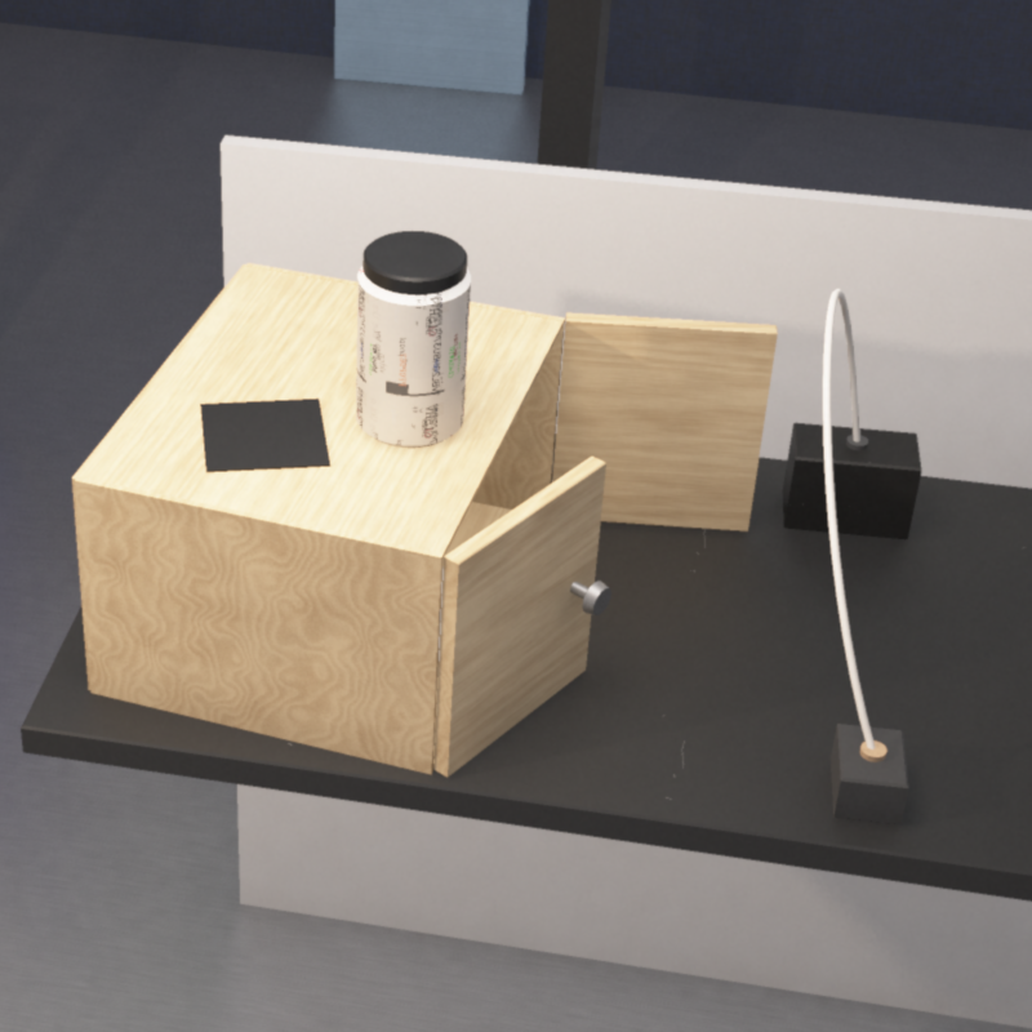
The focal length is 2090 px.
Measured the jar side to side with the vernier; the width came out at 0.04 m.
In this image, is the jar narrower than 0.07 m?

Yes

